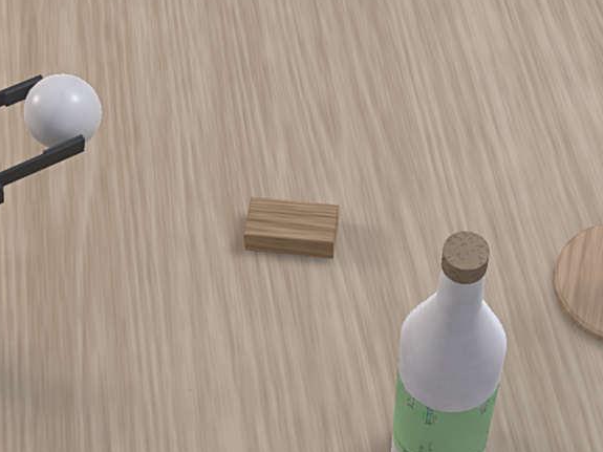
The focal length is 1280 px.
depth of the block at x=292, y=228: 1.17 m
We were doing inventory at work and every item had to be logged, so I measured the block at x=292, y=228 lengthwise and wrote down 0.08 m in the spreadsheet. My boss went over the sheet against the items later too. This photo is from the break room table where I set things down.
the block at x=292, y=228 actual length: 0.08 m
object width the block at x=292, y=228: 0.05 m
